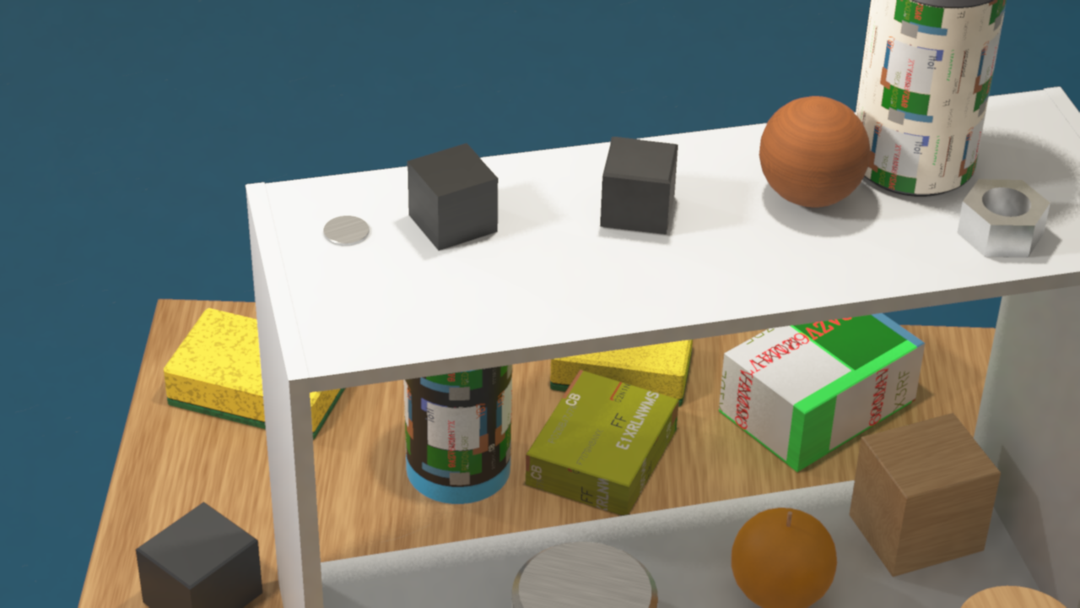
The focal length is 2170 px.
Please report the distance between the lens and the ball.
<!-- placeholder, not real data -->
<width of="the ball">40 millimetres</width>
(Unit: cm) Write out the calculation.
Real size ≈ 5.5 cm
Edge pixels: (775, 190), (853, 112)
Apparent size = √((853 - 775)² + (190 - 112)²) = 110 px
Distance from the camera = focal length · real size / apparent size = 2170 · 5.5 / 110 = 108.5 cm
